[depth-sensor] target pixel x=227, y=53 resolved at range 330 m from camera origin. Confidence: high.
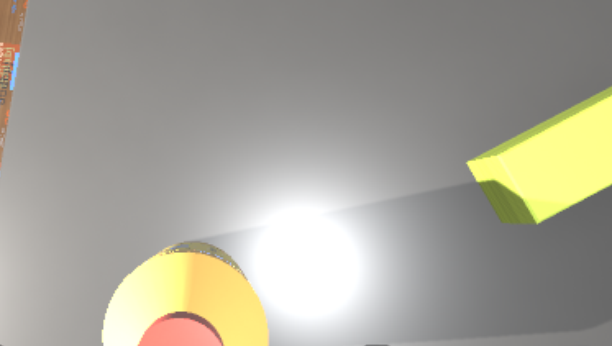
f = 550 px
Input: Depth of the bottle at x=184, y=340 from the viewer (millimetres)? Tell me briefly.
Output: Roughly 172 millimetres.
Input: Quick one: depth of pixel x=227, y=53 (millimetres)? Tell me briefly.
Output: Roughly 333 millimetres. The 330 m figure must have the wrong number or unit.
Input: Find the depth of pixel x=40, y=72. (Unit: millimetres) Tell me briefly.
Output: It's roughly 311 millimetres from the lens.
